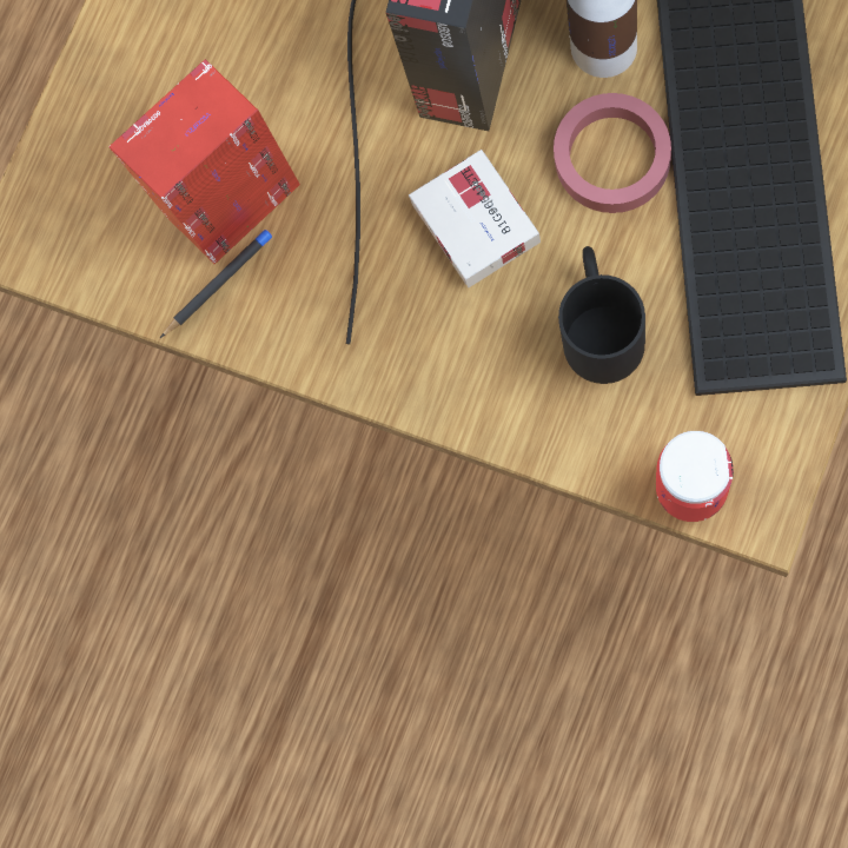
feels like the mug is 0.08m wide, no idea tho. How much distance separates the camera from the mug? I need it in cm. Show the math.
Actual size ~ 7.5 cm
Edges: (558, 315), (644, 315)
Size in pixels = 644 - 558 = 86 px
Focal length ~ 1740 px
Distance from the camera = focal length * actual size / size in pixels = 1740 * 7.5 / 86 = 151.7 cm
